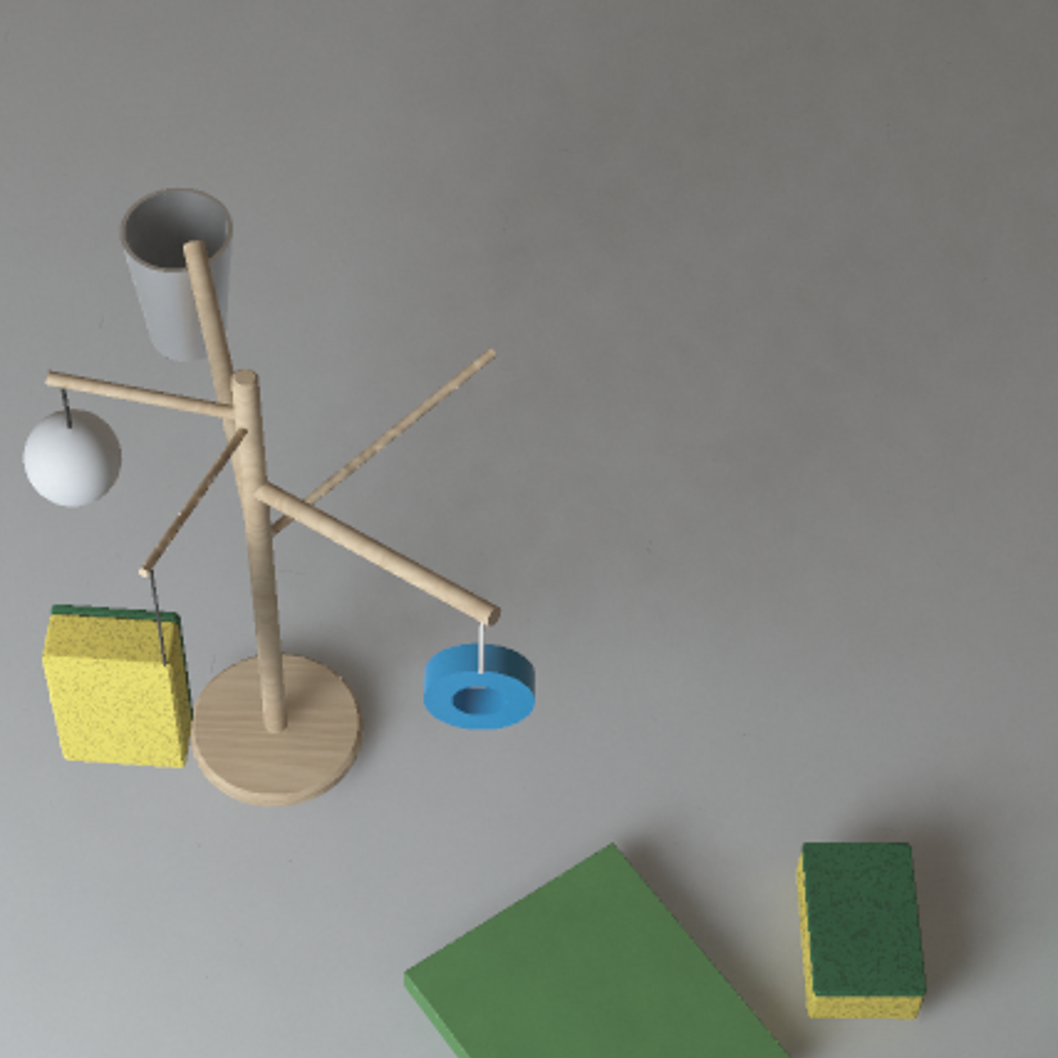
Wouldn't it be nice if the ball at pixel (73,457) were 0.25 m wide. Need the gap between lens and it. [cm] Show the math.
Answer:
Actual size: about 5.4 cm
Endpoints: (26, 457), (120, 457)
Size in pixels = 120 - 26 = 94 px
Focal length: about 2710 px
Distance = focal length * actual size / size in pixels = 2710 * 5.4 / 94 = 155.7 cm
